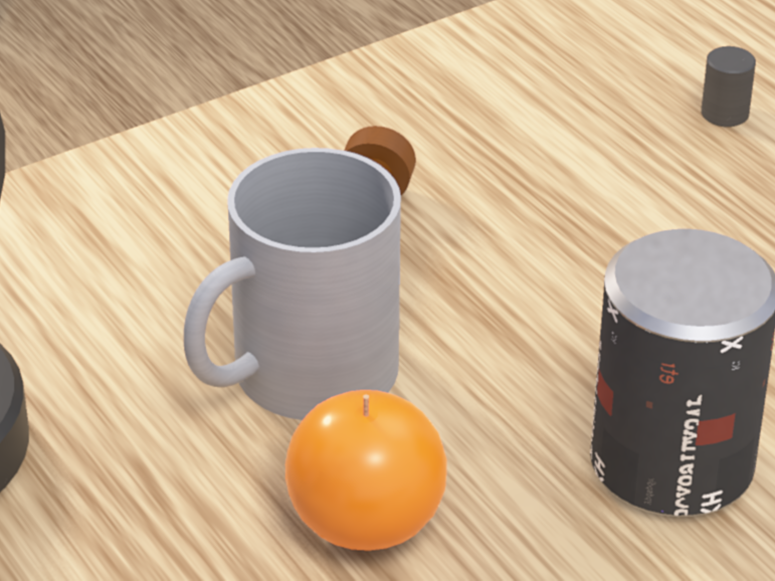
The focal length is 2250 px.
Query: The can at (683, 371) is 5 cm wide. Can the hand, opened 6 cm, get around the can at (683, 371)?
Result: Yep.
